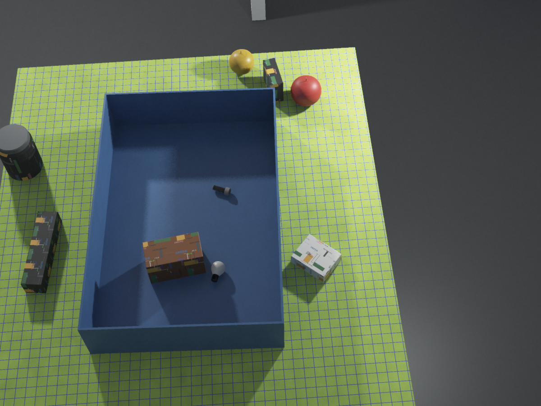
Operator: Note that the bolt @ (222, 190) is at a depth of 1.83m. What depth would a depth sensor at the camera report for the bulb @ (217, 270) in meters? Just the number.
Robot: 1.7
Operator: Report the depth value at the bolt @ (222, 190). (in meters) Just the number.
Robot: 1.83
